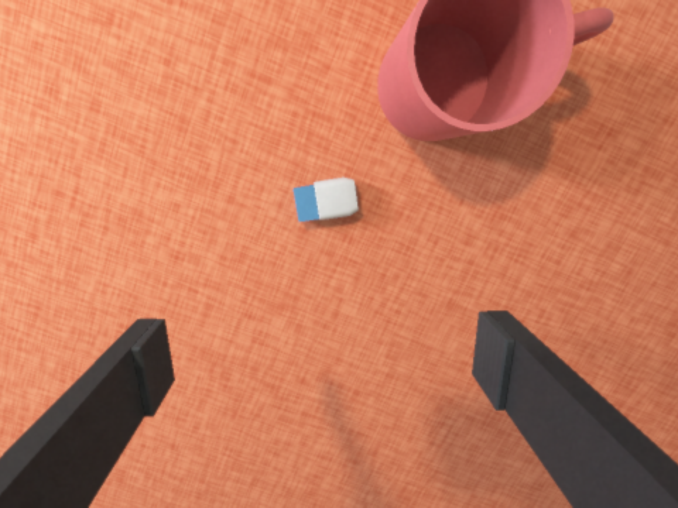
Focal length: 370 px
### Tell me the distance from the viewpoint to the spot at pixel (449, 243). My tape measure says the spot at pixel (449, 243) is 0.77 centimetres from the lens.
That 0.77 centimetres doesn't fit this picture. I'd estimate 27.2 centimetres.

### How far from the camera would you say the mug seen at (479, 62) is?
about 24.1 centimetres

